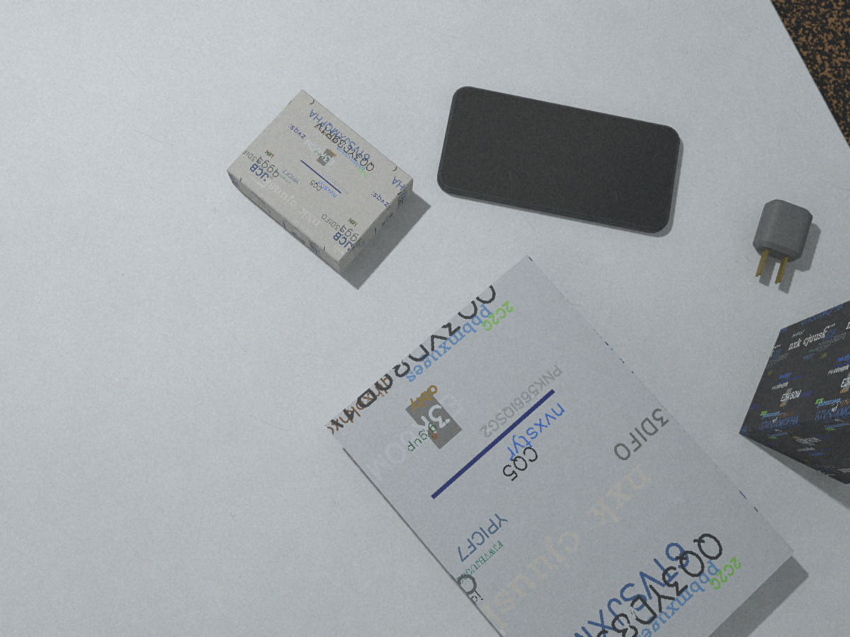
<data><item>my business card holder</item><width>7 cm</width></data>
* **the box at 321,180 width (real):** 9 cm
